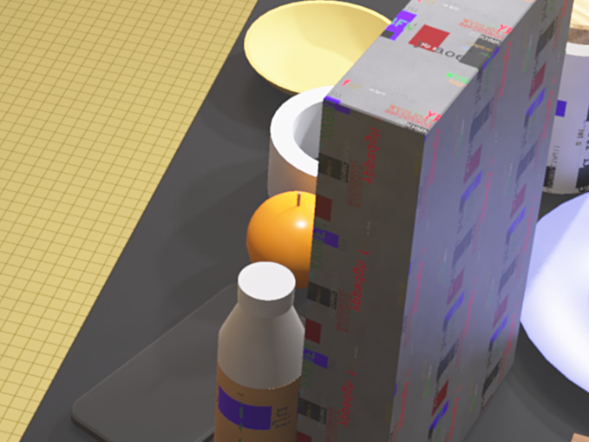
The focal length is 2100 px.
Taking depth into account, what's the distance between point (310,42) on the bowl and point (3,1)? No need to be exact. 145 centimeters
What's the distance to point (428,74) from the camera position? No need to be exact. 98 centimeters
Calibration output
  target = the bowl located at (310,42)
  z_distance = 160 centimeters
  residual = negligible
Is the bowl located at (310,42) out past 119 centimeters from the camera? yes
